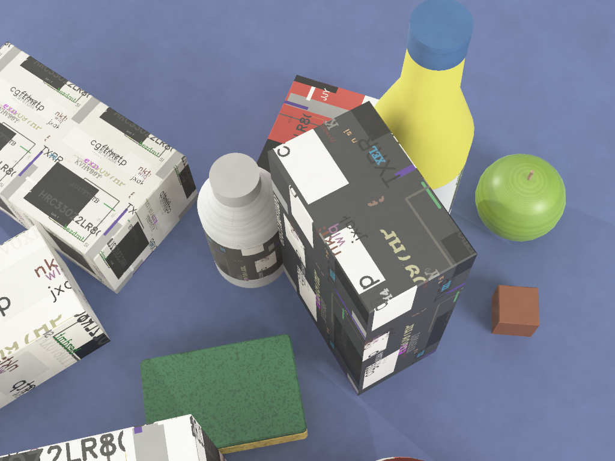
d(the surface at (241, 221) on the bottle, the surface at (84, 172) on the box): 125 mm
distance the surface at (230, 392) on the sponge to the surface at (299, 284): 84 mm
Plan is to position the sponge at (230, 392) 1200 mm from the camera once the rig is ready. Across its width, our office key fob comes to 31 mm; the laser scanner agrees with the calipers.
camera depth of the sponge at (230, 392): 522 mm
